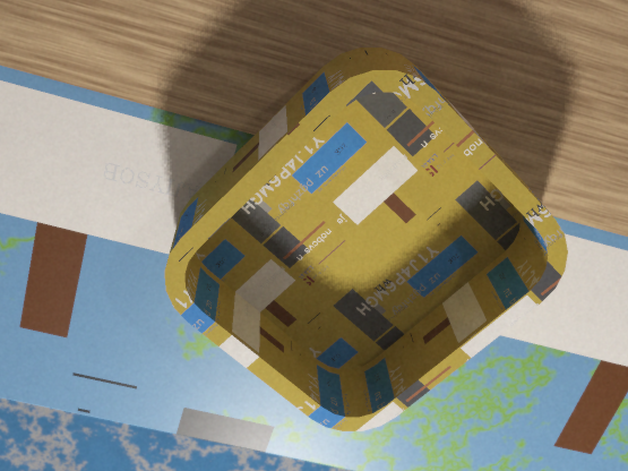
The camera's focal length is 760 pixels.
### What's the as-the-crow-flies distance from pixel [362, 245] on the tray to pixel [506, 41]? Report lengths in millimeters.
78 mm

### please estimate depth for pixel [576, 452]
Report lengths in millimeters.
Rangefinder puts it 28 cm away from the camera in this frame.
280 mm

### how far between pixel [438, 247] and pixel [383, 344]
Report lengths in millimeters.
39 mm

